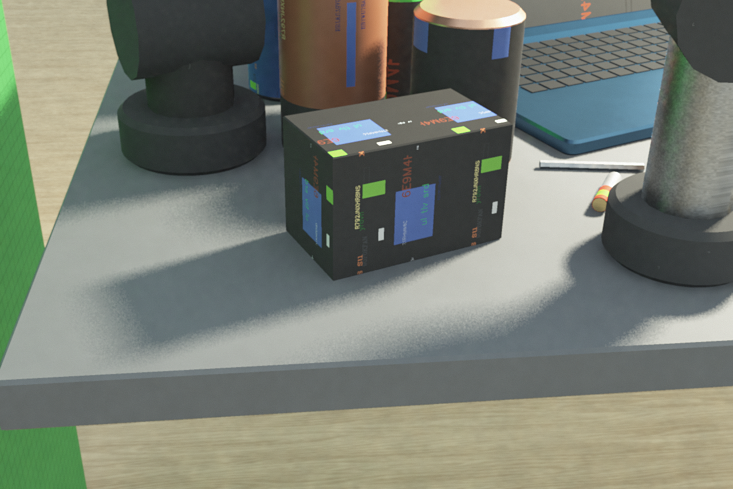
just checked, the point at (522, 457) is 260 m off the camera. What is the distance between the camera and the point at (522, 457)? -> That 260 m doesn't fit this picture. I'd estimate 1.593 m.
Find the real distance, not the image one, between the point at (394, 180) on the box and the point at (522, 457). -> 1.192 m
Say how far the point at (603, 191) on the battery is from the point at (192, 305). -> 0.276 m
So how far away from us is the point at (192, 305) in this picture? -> 0.488 m
